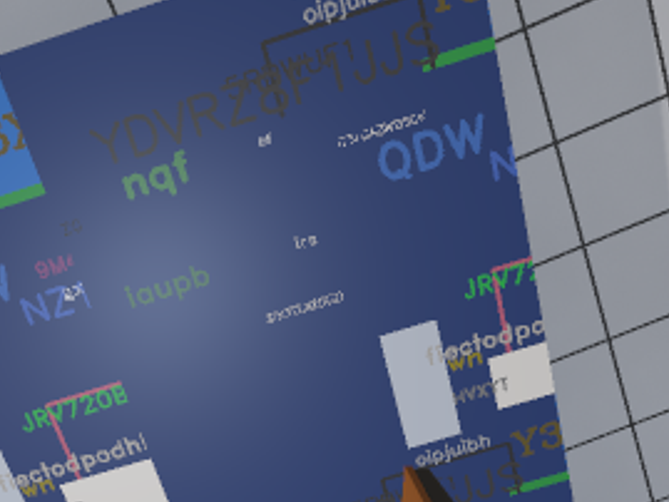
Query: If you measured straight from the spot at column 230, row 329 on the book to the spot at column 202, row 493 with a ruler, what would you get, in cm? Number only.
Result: 5.1
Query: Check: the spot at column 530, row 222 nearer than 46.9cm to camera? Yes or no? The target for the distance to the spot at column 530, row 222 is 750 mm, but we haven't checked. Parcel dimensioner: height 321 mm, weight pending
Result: yes
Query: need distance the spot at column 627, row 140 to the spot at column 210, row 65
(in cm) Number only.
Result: 12.1
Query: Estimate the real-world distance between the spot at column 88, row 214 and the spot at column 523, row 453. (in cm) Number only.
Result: 13.9
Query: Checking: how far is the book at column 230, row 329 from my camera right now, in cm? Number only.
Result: 16.3
